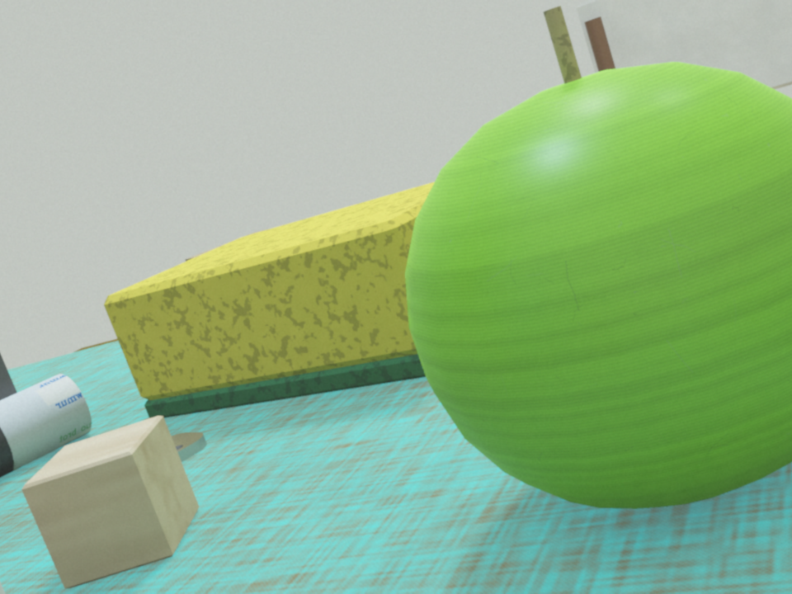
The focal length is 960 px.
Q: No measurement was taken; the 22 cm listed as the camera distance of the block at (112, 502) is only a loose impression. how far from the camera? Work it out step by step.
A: Actual size ~ 3.0 cm
Edge pixels: (40, 532), (186, 474)
Size in pixels = sqrt((186 - 40)**2 + (532 - 474)**2) = 157 px
Depth = focal length * actual size / size in pixels = 960 * 3.0 / 157 = 18.3 cm
